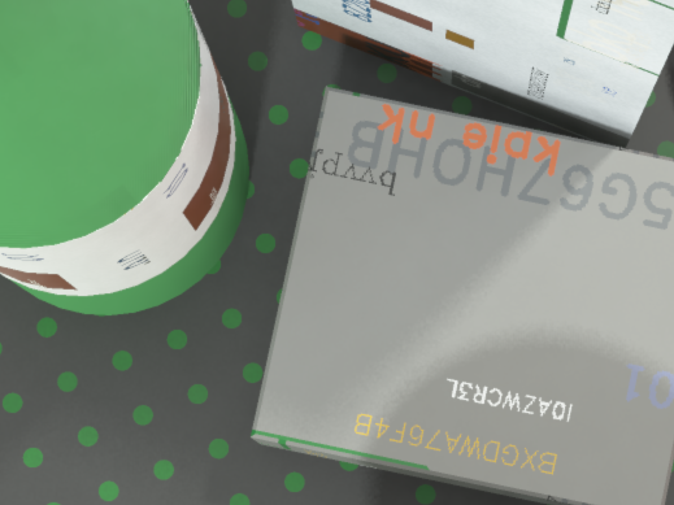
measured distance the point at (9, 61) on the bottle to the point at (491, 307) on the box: 17.1 centimetres
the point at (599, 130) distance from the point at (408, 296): 5.5 centimetres
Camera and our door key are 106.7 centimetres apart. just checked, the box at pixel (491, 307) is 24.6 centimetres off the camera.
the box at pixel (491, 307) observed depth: 24.6 centimetres
